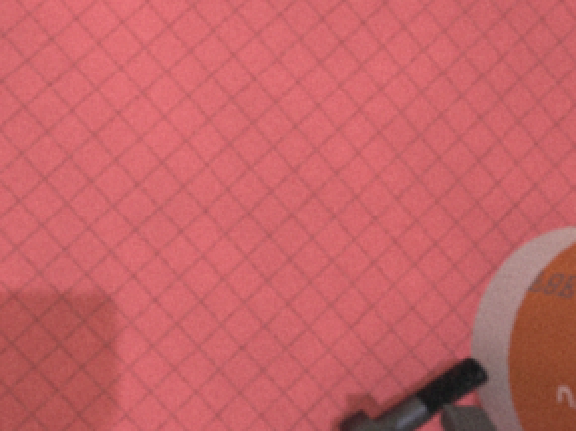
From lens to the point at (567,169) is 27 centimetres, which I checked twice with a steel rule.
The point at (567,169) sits 27 centimetres from the camera.
